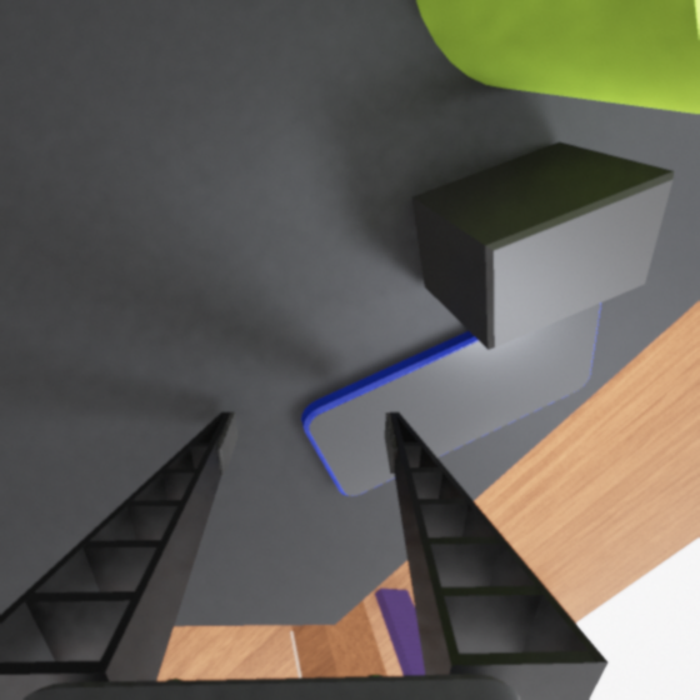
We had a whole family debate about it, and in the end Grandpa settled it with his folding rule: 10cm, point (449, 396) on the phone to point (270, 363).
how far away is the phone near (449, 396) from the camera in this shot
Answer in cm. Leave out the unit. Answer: 22.4
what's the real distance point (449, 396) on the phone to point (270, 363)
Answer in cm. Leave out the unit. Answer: 10
